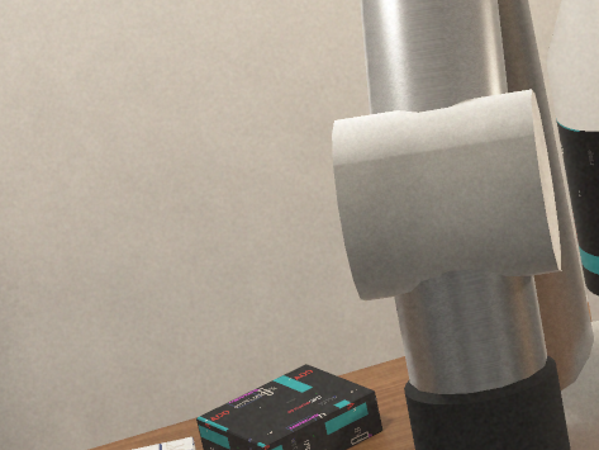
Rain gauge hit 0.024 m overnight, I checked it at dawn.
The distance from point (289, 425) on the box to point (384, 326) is 0.36 m.
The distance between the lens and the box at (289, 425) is 1.92 m.
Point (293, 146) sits 2.21 m from the camera.
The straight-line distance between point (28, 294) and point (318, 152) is 0.22 m.
